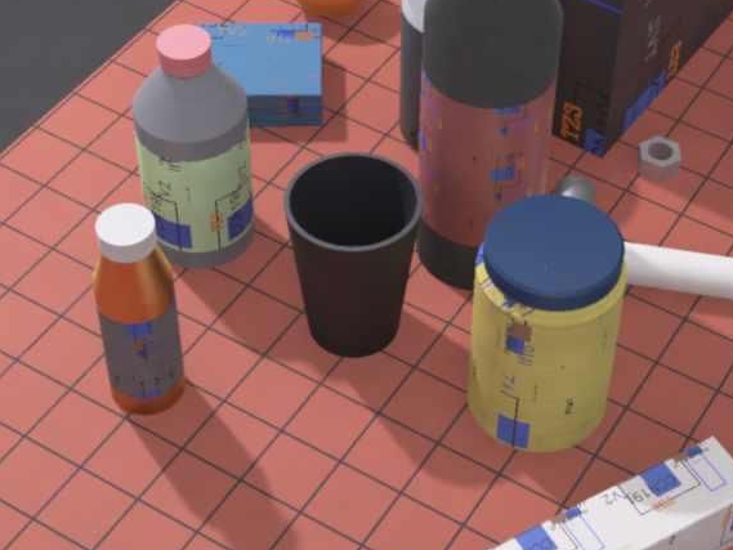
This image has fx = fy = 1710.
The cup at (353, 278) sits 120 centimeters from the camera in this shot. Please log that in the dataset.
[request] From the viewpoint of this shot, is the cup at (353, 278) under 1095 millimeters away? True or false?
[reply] False
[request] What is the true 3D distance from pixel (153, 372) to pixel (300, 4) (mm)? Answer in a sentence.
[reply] I get 451 millimeters.
